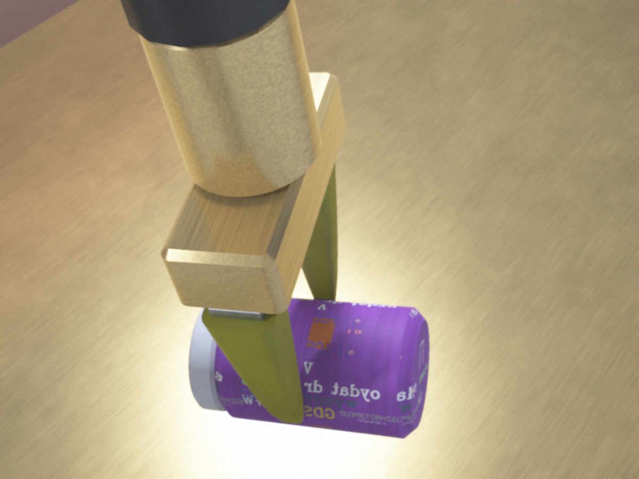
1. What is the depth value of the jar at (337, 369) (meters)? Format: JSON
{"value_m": 0.448}
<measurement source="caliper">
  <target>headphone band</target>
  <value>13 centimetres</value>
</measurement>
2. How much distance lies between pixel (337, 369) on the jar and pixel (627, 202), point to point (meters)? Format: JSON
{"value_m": 0.406}
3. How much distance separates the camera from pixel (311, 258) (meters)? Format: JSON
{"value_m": 0.476}
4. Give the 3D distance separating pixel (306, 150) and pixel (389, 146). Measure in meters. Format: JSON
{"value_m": 0.448}
